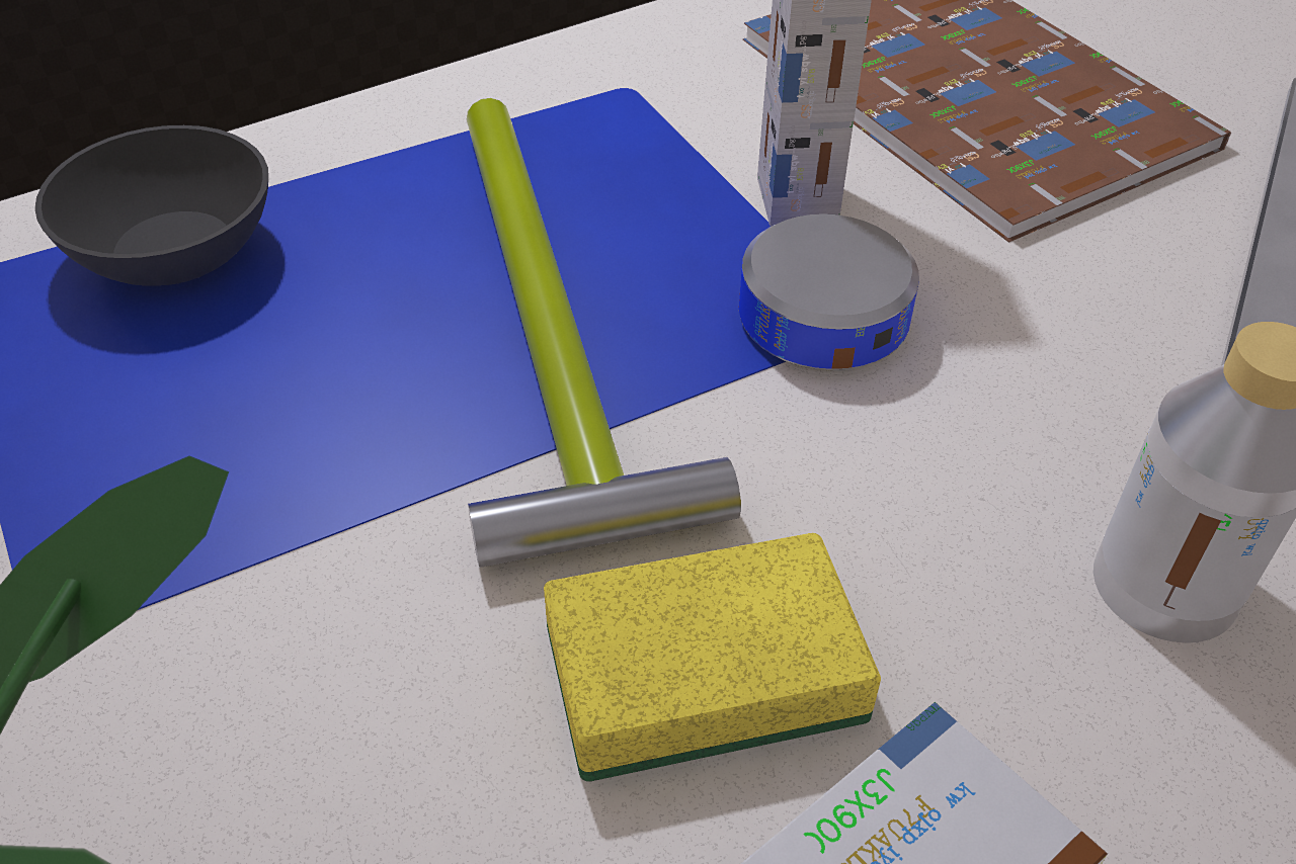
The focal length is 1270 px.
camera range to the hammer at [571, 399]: 55.5 cm
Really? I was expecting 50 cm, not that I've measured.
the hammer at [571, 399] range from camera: 55.5 cm
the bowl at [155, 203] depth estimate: 67.9 cm
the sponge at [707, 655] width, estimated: 7.6 cm
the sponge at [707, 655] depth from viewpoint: 46.1 cm
